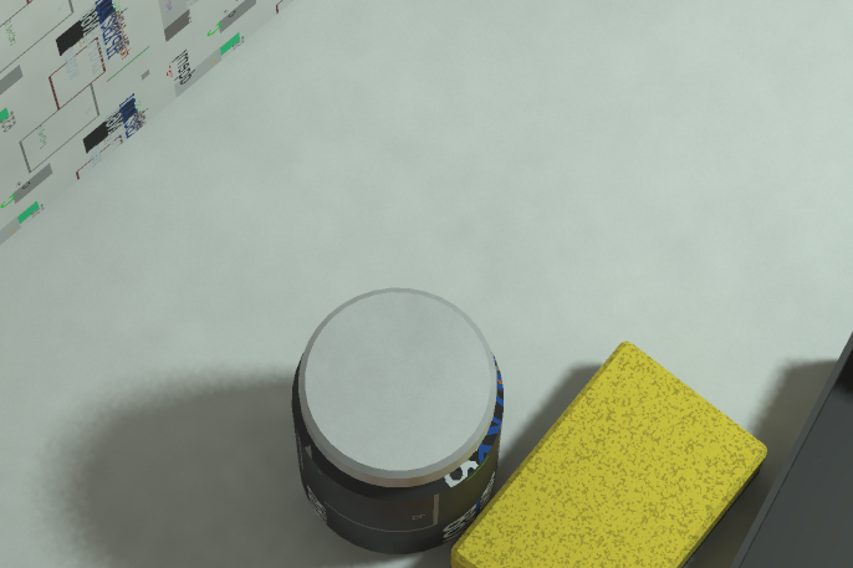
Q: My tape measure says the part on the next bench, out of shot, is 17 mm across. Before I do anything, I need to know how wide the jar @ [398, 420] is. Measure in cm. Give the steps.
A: Depth ~ 101.7 cm
Opposite edges: (294, 421), (501, 421)
Span in pixels = 501 - 294 = 207 px
Focal length ~ 3360 px
Actual span = depth * span in pixels / focal length = 101.7 * 207 / 3360 = 6.3 cm
